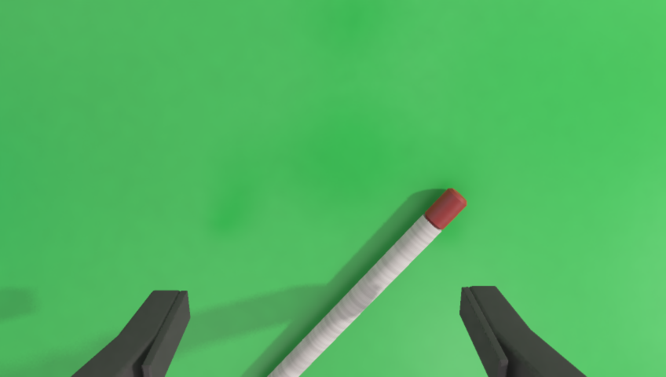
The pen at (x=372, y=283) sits 18.4 centimetres from the camera.
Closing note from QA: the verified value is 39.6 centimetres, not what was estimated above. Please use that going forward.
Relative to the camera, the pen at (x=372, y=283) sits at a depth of 39.6 centimetres.
